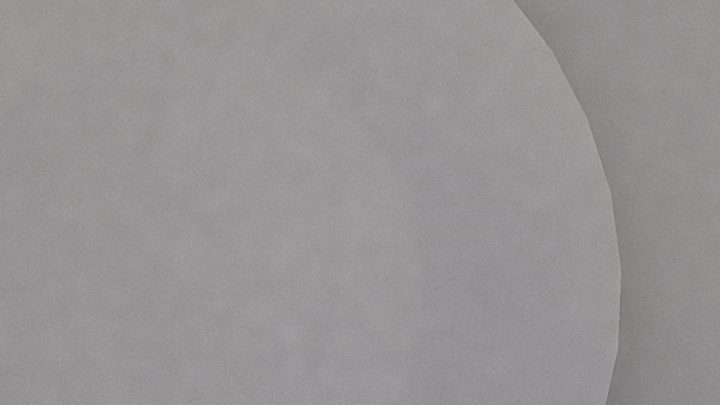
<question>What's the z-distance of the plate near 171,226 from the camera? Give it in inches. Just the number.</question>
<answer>24.2</answer>
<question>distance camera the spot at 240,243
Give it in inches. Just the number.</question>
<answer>24.2</answer>
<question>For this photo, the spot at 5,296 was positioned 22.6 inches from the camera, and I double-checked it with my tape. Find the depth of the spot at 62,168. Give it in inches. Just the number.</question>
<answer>22.8</answer>
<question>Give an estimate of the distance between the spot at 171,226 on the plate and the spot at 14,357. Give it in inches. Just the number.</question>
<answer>1.8</answer>
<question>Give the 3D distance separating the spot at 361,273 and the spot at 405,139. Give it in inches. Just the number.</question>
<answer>1.3</answer>
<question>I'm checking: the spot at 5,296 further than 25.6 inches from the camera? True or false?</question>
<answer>false</answer>
